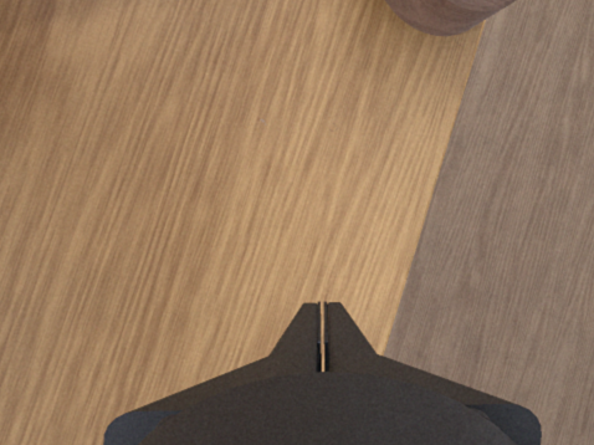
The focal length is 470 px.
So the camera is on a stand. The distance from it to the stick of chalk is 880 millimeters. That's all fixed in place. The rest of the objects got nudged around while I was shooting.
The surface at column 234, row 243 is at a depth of 164 millimeters.
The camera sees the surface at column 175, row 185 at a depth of 159 millimeters.
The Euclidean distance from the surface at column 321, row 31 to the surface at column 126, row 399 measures 143 millimeters.
